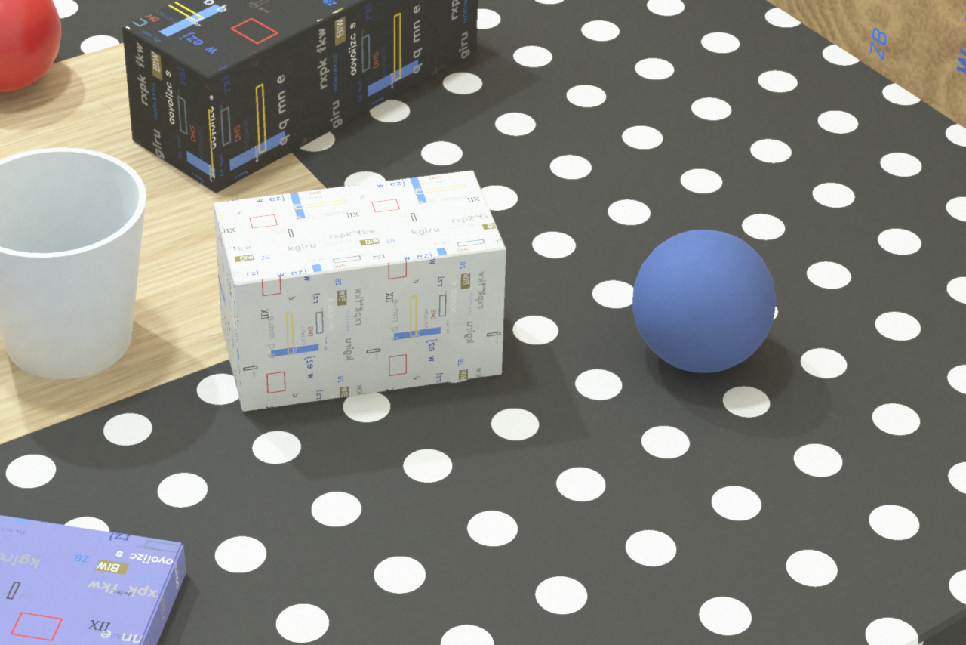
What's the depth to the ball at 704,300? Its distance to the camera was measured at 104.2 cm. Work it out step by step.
Depth ≈ 104.2 cm (as stated)
No estimate is needed, so the answer is 104.2 cm.
